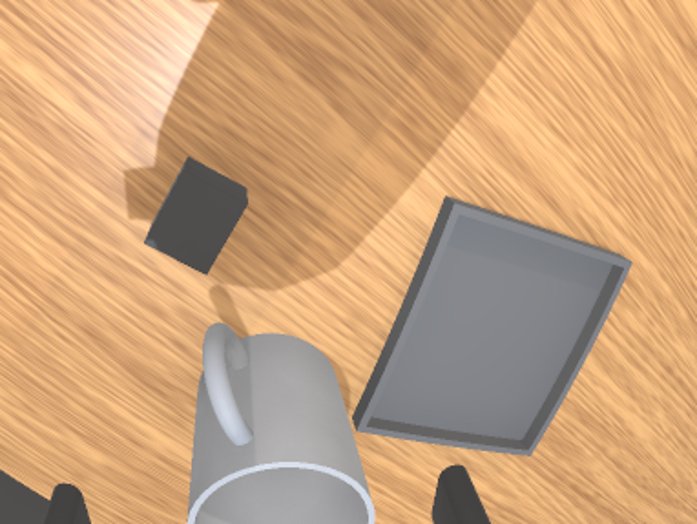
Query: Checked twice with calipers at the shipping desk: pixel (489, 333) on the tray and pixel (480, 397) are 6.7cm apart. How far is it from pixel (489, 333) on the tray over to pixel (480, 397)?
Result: 6.7cm.
